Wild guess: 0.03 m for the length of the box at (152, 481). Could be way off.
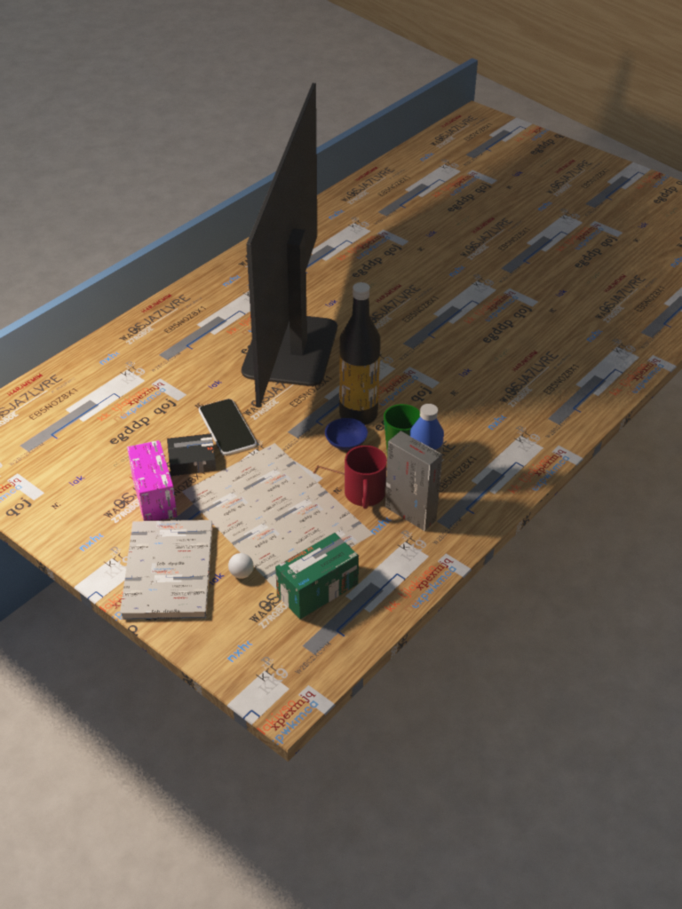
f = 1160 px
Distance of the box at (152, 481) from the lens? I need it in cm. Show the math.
Physical span: about 14.3 cm
Edges: (143, 443), (162, 519)
Span in the image = sqrt((162 - 143)^2 + (519 - 443)^2) = 78 px
Depth = focal length * physical span / span in the image = 1160 * 14.3 / 78 = 212.7 cm
